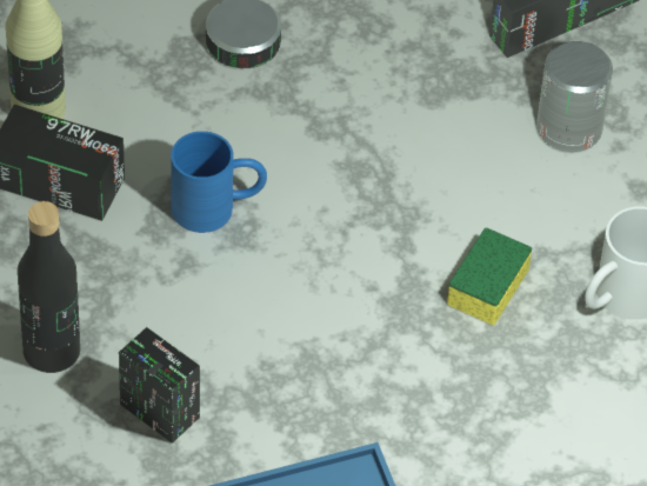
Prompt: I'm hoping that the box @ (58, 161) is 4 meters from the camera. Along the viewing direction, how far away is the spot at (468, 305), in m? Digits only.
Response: 3.25

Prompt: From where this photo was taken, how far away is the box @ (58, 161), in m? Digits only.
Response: 3.28

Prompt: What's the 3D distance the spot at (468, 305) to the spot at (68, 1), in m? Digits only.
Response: 0.62

